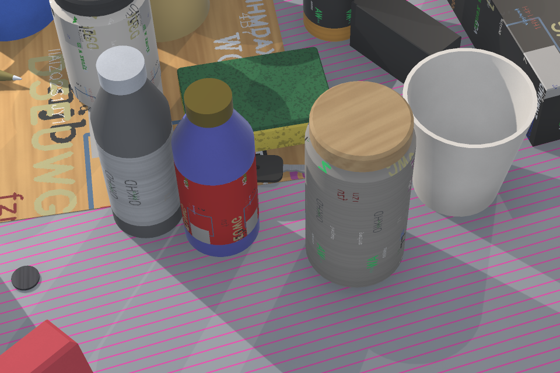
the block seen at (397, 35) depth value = 0.86 metres
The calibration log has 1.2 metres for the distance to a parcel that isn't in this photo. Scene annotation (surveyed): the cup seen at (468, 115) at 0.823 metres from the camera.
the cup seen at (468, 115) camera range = 0.823 metres
